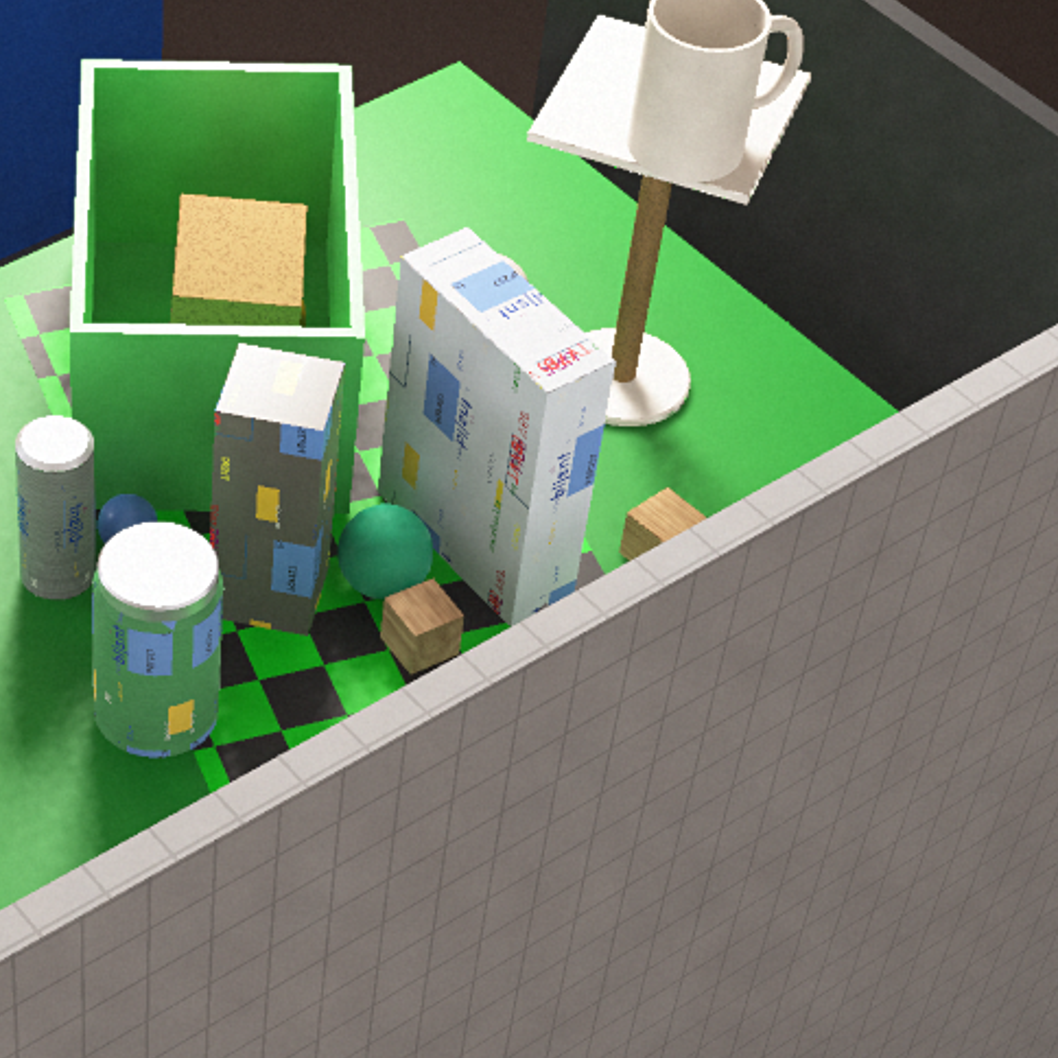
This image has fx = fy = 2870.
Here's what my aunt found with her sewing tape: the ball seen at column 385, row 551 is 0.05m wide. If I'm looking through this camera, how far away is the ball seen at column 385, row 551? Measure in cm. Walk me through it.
True span = 5.0 cm, as given
Endpoints: (342, 566), (427, 532)
Span in the image = √((427 − 342)² + (566 − 532)²) = 92 px
Distance from the camera = focal length × true span ÷ span in the image = 2870 × 5.0 ÷ 92 = 156.0 cm
